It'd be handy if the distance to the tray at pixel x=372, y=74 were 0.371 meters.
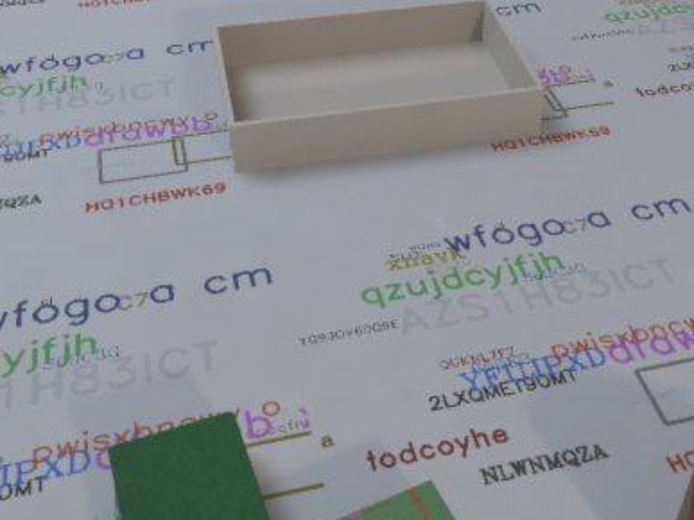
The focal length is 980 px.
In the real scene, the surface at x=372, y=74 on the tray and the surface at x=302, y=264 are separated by 0.23 meters, point to point.
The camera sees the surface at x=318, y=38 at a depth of 0.813 meters.
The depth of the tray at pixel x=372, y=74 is 0.805 meters.
